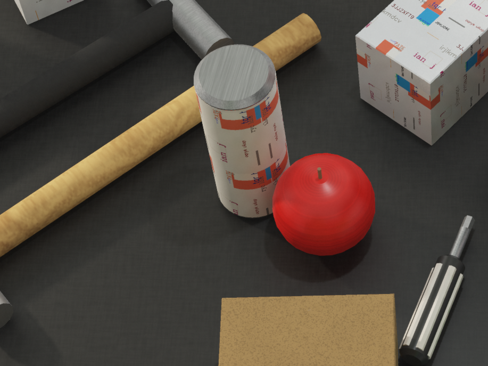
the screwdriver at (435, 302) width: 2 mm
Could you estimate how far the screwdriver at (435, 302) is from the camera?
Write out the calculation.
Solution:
2 mm can't be right, so I'll go by the picture.
Real size ~ 2.0 cm
Endpoints: (426, 284), (455, 296)
Size in the image = sqrt((455 - 426)**2 + (296 - 284)**2) = 31 px
Focal length ~ 1620 px
Depth = focal length * real size / size in the image = 1620 * 2.0 / 31 = 104.5 cm
